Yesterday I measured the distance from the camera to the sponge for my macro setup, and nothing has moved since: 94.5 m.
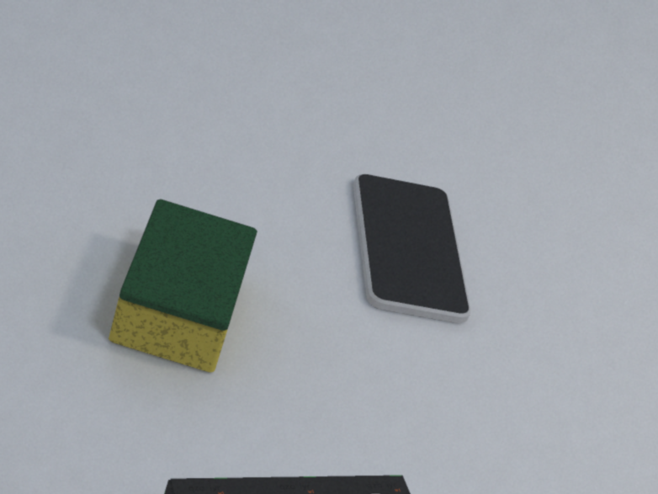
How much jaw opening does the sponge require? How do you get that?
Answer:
94.5 m can't be right, so I'll go by the picture.
Depth: about 94.5 cm
Edges: (129, 268), (236, 301)
Apparent size = sqrt((236 - 129)^2 + (301 - 268)^2) = 112 px
Focal length: about 1620 px
Real size = depth * apparent size / focal length = 94.5 * 112 / 1620 = 6.5 cm
